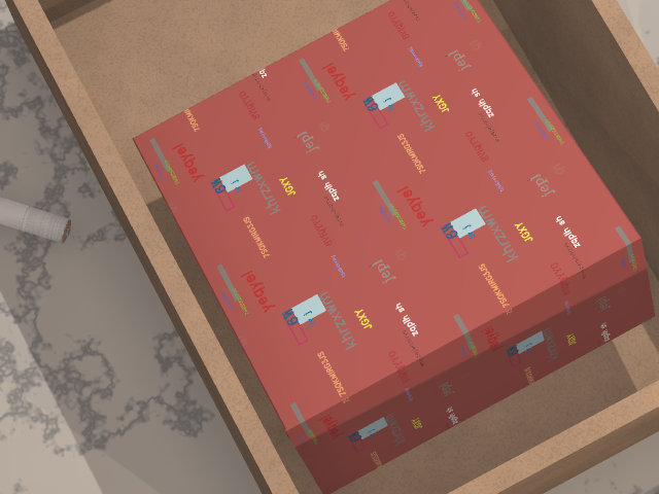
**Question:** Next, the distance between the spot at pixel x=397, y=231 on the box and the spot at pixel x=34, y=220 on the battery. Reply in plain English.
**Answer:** In the real scene, the spot at pixel x=397, y=231 on the box and the spot at pixel x=34, y=220 on the battery are separated by 9.2 in, point to point.

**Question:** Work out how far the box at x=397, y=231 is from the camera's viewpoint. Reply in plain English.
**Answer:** The box at x=397, y=231 sits 39 in from the camera.

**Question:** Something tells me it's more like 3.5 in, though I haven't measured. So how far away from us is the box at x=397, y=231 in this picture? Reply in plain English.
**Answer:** The range from the camera to the box at x=397, y=231 is 39 in.

